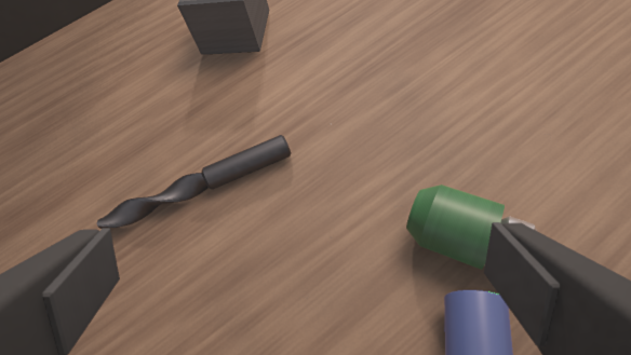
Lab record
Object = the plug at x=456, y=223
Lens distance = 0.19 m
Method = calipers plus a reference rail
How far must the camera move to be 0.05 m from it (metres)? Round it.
0.14 m
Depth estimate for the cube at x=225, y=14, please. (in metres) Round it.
0.29 m
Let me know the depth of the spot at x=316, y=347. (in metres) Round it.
0.2 m
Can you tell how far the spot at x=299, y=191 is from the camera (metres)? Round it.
0.25 m
